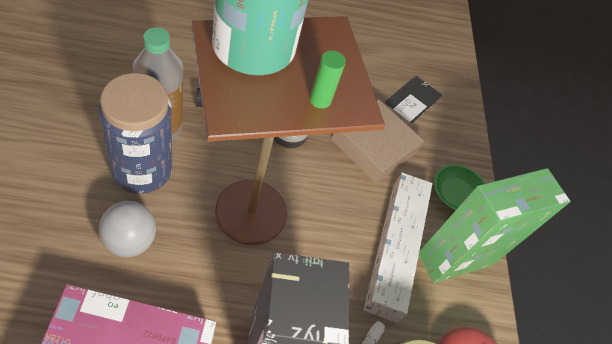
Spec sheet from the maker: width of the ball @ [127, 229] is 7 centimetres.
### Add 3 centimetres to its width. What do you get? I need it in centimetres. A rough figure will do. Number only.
10

